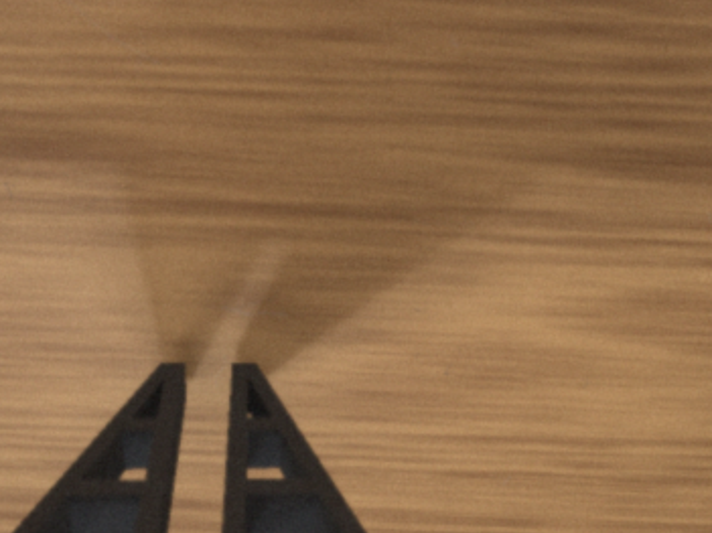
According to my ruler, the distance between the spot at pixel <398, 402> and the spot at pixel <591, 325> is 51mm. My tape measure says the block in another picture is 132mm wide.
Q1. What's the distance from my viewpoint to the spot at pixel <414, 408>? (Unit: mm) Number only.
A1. 196

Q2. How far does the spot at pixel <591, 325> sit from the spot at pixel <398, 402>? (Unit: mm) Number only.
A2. 51

